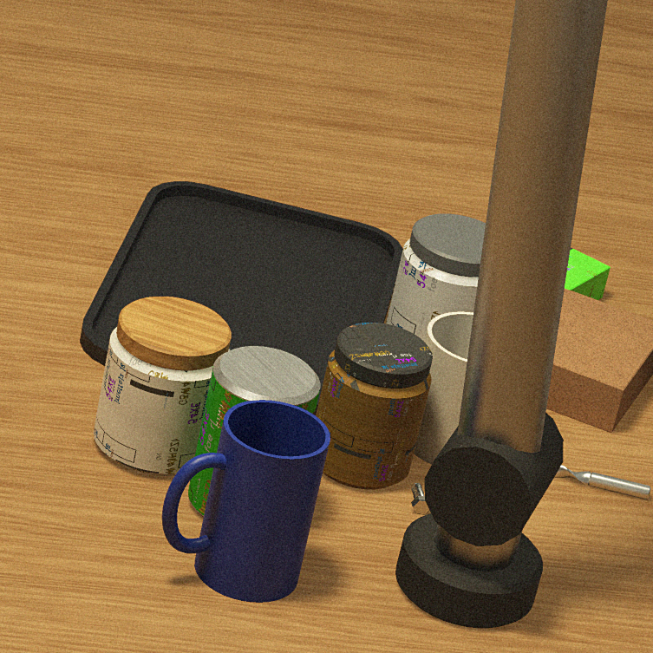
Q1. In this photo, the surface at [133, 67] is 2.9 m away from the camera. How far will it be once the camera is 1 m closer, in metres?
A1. 1.9 m

